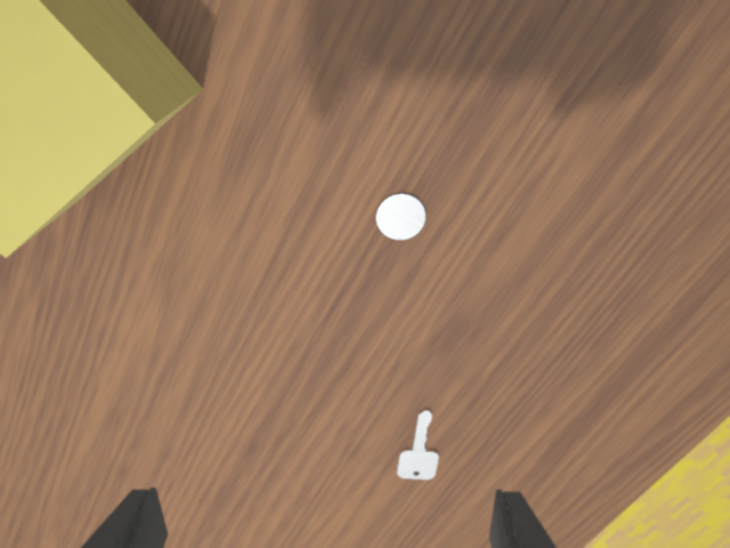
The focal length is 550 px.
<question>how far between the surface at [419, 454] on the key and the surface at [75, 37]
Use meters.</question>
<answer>0.261 m</answer>
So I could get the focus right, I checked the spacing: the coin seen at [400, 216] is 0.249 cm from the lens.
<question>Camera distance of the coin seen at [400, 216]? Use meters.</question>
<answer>I think there's been a mix-up: it looks like 0.249 m, not 0.249 cm.</answer>
